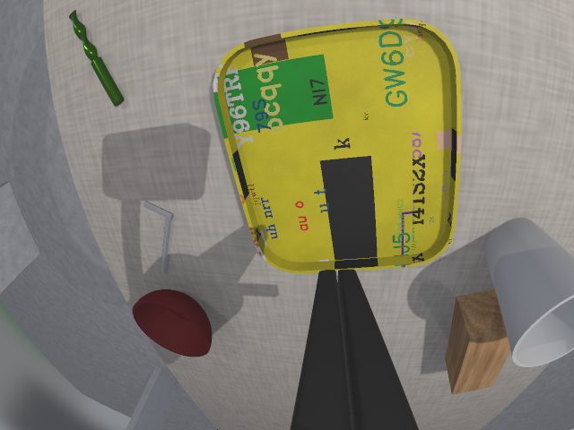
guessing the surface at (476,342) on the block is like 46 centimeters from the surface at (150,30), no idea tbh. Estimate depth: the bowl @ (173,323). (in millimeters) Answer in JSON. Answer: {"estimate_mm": 322}
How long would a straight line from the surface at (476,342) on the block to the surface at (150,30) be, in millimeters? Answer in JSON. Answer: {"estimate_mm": 359}
